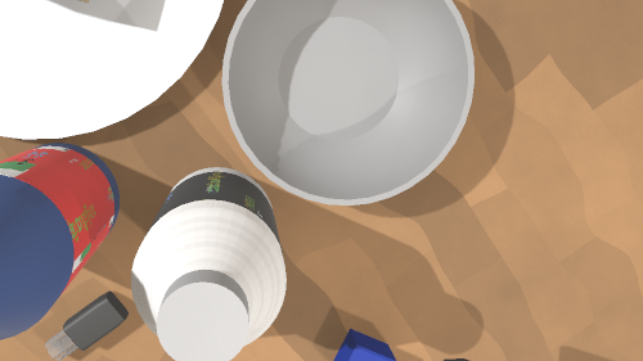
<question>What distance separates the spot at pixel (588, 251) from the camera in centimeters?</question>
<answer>around 37.3 centimeters</answer>
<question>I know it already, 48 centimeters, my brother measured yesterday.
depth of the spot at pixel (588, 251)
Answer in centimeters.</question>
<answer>48 centimeters</answer>
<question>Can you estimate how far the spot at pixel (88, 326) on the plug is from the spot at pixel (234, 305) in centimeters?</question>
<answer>around 20.6 centimeters</answer>
